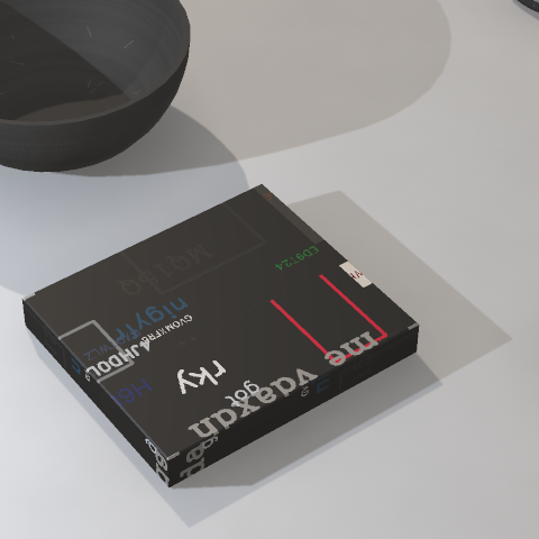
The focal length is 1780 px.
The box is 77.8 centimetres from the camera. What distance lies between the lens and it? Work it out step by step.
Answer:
Depth = 77.8 cm (your figure)
No estimate is needed, so the answer is 77.8 cm.
